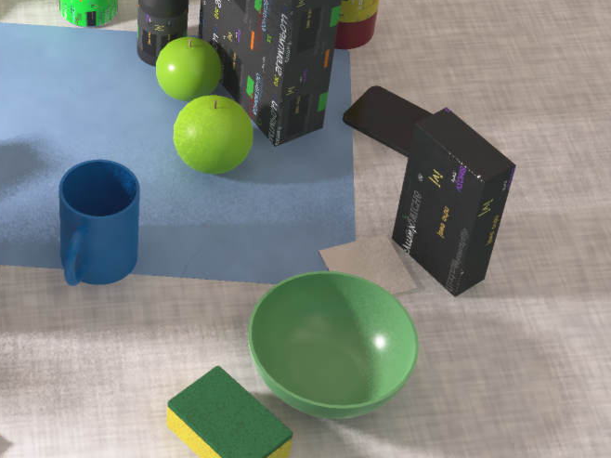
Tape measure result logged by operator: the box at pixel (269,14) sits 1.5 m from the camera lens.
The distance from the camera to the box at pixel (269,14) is 1.5 m.
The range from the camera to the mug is 1.4 m.
